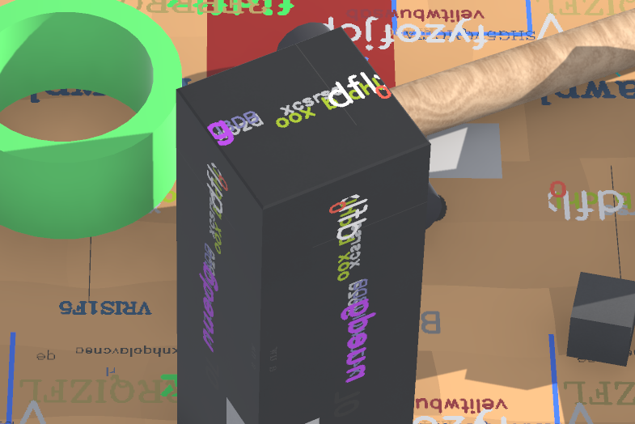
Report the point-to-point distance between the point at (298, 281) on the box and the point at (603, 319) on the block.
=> 0.21 m
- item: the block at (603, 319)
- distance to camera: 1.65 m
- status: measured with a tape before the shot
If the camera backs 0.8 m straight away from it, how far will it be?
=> 2.45 m
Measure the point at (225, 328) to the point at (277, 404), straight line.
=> 0.04 m
